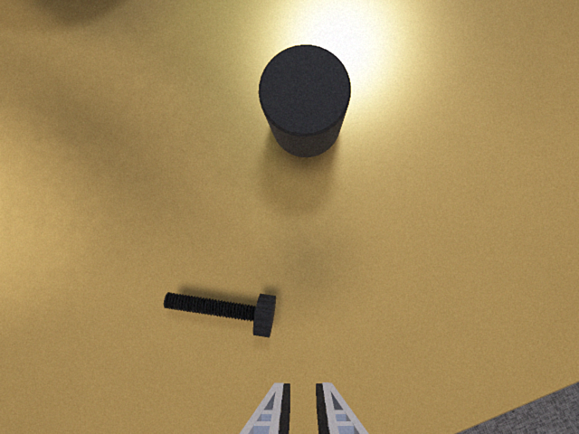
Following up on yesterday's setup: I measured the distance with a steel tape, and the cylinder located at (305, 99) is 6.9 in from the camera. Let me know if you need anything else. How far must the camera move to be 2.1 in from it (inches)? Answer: 4.8 in
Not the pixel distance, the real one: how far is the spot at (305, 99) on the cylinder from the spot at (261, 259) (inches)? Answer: around 4.1 in
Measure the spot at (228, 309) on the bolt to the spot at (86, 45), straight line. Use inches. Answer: around 7.4 in
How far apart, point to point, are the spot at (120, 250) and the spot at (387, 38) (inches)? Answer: around 8.3 in
